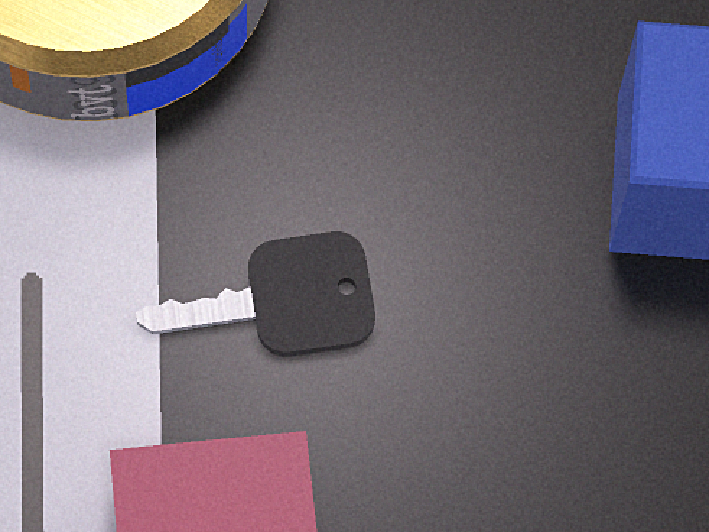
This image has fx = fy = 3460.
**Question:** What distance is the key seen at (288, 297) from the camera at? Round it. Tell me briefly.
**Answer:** 76 cm from the camera.

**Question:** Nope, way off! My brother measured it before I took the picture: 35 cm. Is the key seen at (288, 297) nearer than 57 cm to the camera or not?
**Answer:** Yes.

